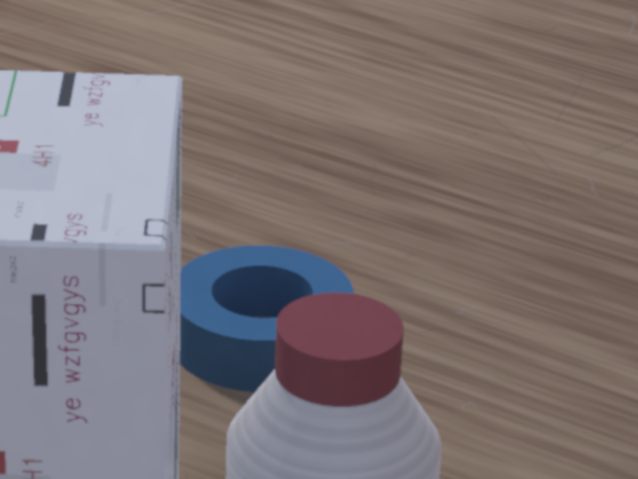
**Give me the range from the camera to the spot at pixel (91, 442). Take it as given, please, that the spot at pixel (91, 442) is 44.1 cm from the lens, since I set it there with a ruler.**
44.1 cm

